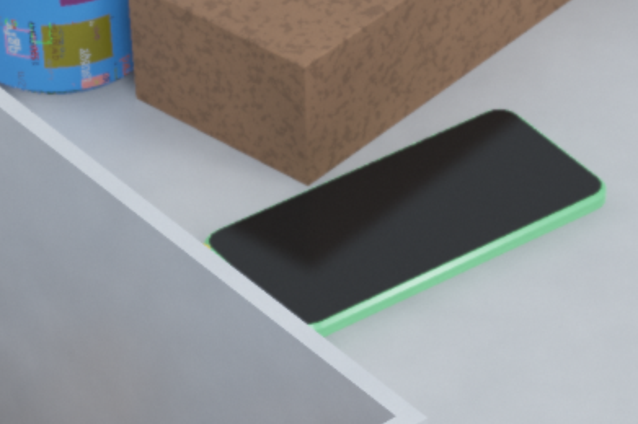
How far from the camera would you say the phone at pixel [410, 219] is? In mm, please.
1275 mm

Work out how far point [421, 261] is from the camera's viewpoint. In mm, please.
1253 mm

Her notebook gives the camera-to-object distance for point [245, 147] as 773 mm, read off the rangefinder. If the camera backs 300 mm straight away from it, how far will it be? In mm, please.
1073 mm

